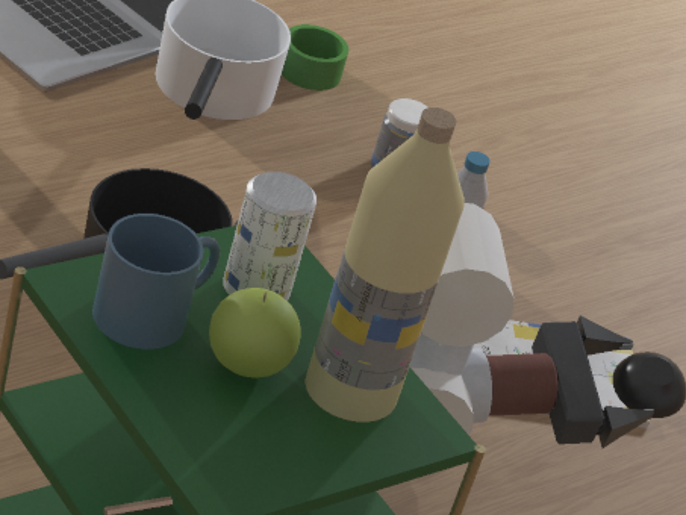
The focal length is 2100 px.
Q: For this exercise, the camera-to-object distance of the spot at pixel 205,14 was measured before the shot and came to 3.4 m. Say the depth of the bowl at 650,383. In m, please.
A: 2.71
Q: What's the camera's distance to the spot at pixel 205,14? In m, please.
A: 3.4
